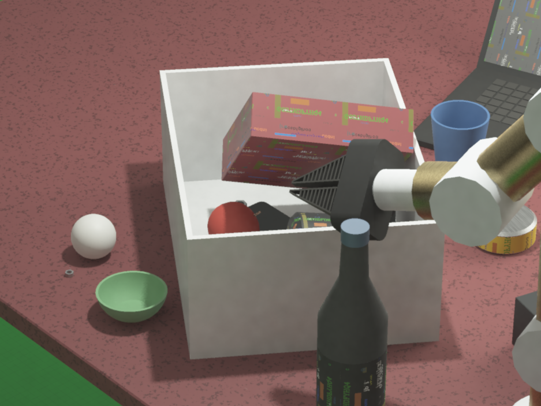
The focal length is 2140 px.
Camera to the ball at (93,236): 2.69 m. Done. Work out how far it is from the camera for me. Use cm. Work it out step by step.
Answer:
Depth ≈ 269.0 cm (from the question)
There's nothing to calculate: the depth is 269.0 cm.
